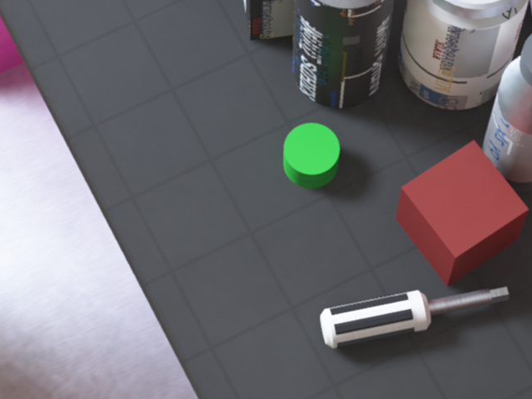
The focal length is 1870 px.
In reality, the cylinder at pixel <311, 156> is 3 cm wide.
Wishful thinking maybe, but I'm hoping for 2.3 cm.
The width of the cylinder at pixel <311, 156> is 3 cm.
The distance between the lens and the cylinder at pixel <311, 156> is 104.1 cm.
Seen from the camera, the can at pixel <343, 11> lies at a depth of 95.7 cm.
